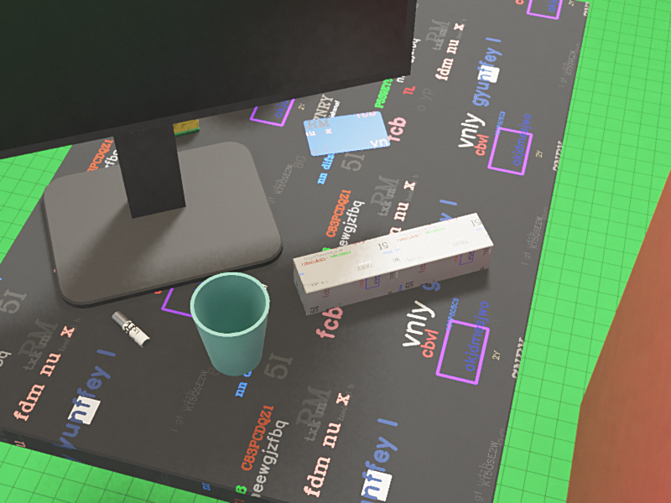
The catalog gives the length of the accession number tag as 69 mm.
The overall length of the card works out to 85 mm.
